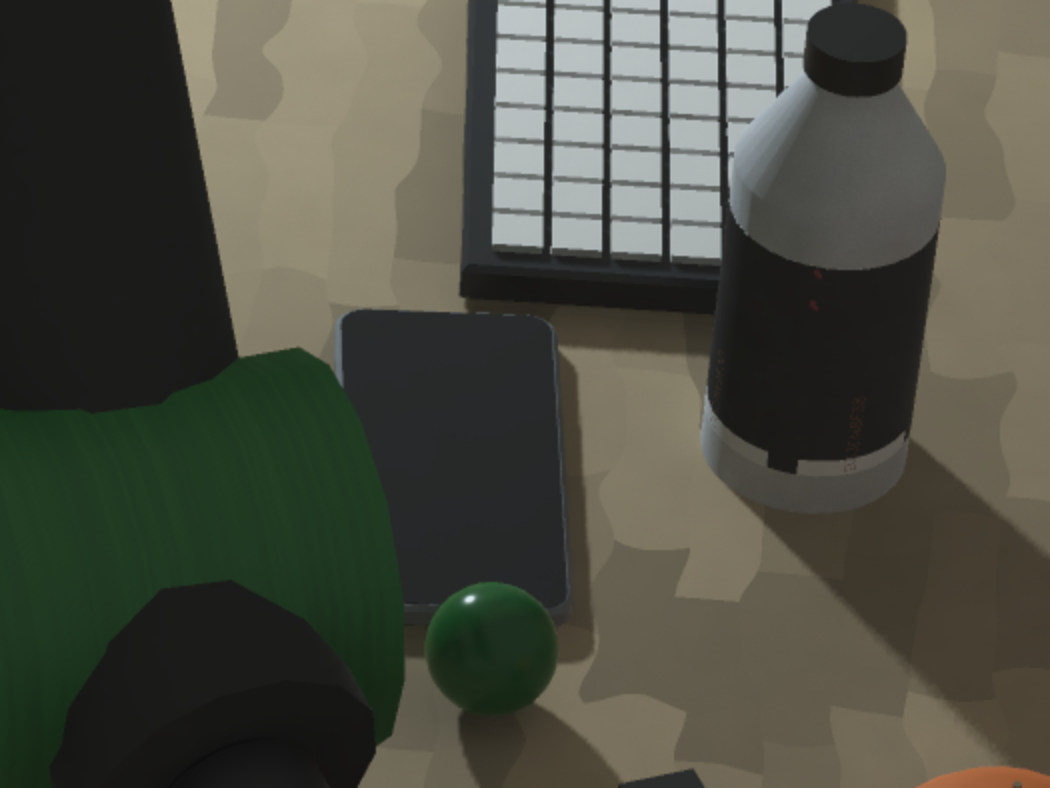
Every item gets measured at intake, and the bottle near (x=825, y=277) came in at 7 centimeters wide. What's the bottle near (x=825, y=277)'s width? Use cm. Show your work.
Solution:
Real size ≈ 7.0 cm (your figure)
There's nothing to calculate: the width is 7.0 cm.
